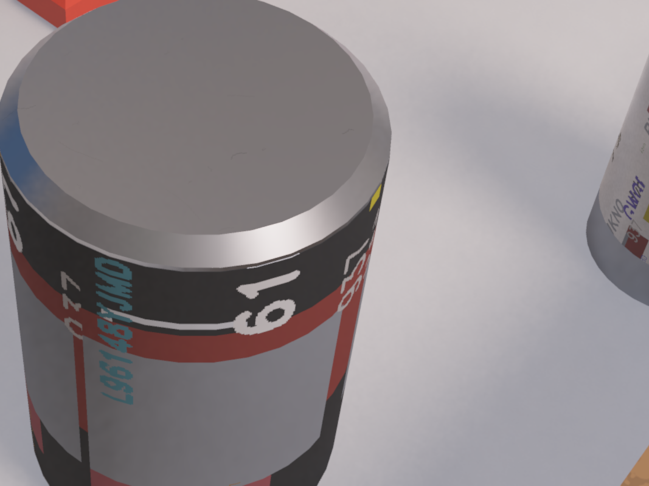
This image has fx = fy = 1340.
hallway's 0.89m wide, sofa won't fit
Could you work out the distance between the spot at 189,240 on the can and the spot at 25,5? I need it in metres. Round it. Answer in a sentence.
The 3D distance between the spot at 189,240 on the can and the spot at 25,5 comes to 0.23m.

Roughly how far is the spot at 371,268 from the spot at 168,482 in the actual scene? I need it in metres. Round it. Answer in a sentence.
From the spot at 371,268 to the spot at 168,482 it is 0.11m.

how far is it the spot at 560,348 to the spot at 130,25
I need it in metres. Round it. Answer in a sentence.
Between the spot at 560,348 and the spot at 130,25, the distance is 0.16m.

